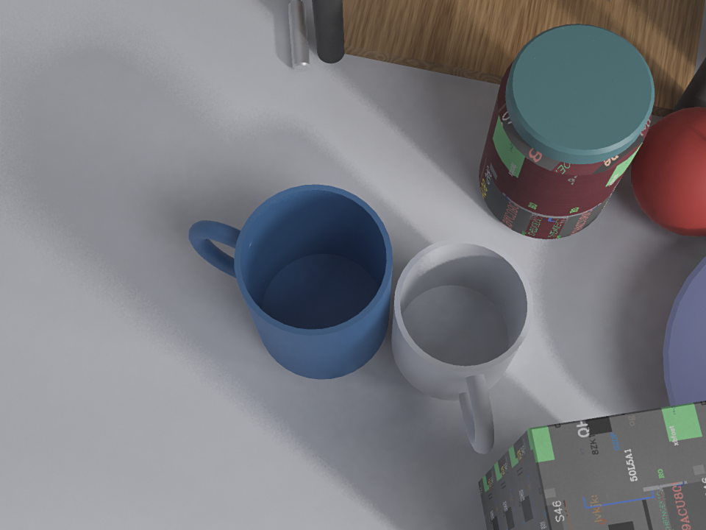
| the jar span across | 7.6cm. |
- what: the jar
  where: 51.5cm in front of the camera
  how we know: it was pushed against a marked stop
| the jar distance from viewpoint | 51.5cm. |
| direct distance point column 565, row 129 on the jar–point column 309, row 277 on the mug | 18.3cm. |
